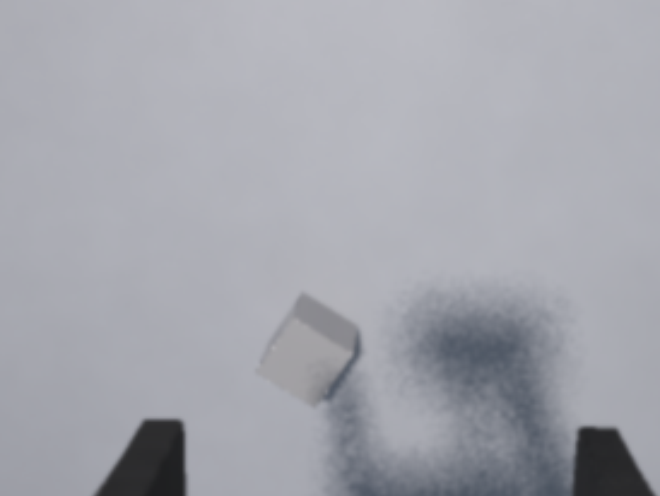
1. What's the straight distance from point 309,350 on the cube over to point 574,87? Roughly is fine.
Around 15 centimeters.
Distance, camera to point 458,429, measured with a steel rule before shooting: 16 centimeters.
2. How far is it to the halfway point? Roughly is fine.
That comes to 8 centimeters.
